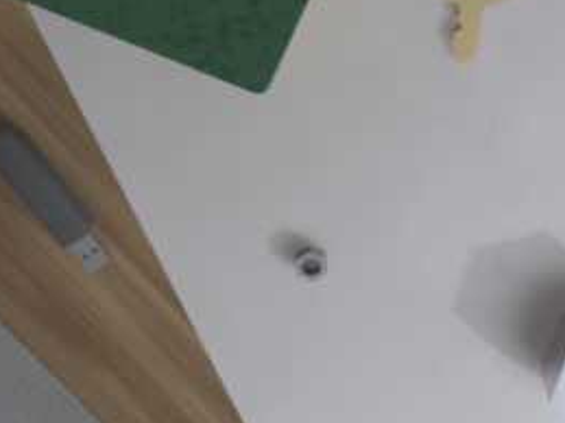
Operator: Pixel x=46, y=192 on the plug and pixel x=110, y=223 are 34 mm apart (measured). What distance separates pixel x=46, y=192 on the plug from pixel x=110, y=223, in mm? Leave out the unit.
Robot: 34
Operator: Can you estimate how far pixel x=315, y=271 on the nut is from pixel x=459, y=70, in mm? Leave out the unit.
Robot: 102
